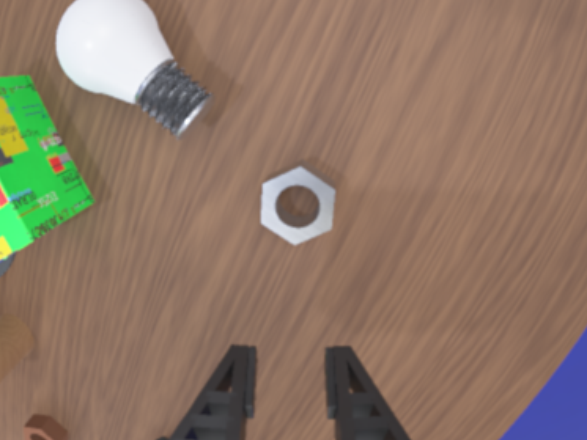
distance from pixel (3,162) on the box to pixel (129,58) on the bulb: 7.5 cm
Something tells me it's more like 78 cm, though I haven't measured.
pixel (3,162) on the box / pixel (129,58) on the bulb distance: 7.5 cm
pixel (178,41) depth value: 19.4 cm
